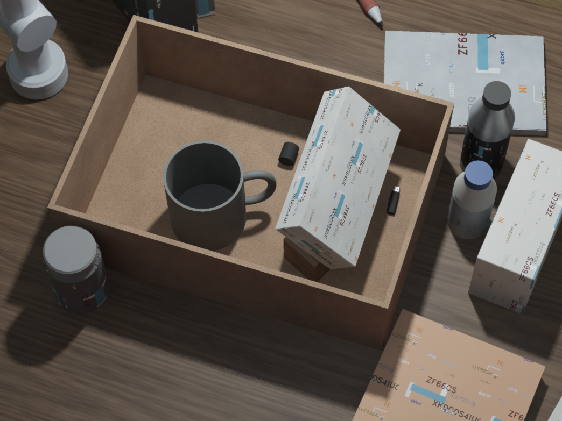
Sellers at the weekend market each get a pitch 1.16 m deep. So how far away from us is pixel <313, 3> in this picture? It's about 1.87 m away.
